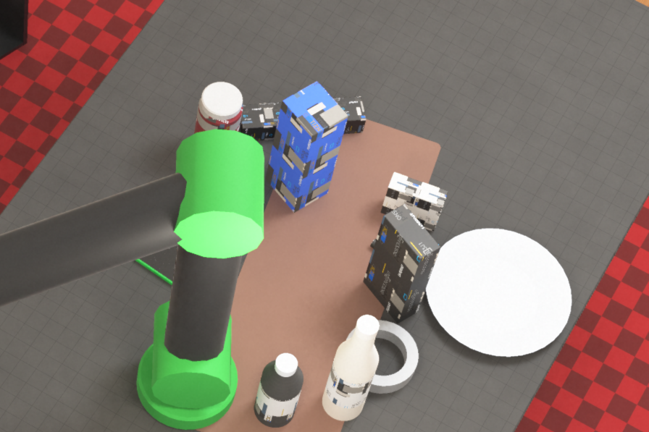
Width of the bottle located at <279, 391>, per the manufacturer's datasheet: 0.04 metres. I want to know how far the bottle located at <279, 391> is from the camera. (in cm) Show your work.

True size ≈ 4.0 cm (your figure)
Endpoints: (259, 385), (299, 395)
Size in pixels = √((299 - 259)² + (395 - 385)²) = 41 px
Focal length ≈ 2110 px
Depth = focal length × true size / size in pixels = 2110 × 4.0 / 41 = 205.9 cm
